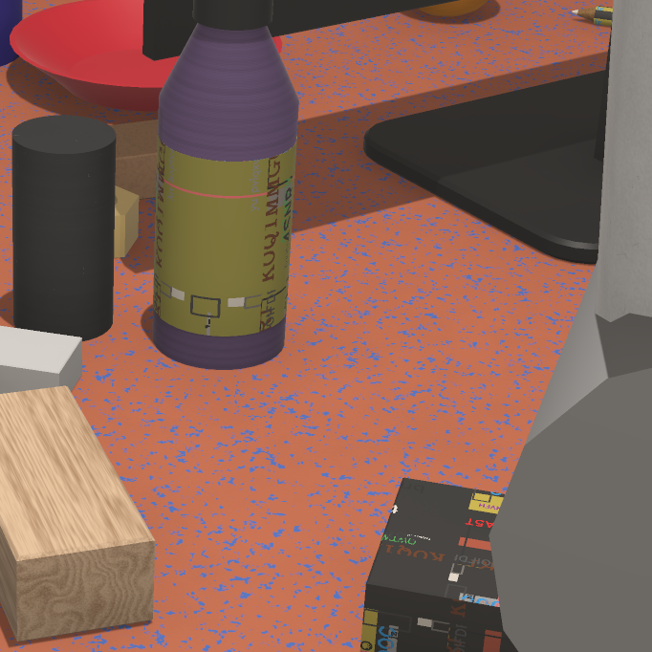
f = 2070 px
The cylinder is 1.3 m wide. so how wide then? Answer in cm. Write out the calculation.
1.3 m can't be right, so I'll go by the picture.
Depth ≈ 82.0 cm
Endpoints: (12, 228), (114, 228)
Apparent span = 114 - 12 = 102 px
Real span = depth × apparent span / focal length = 82.0 × 102 / 2070 = 4.0 cm
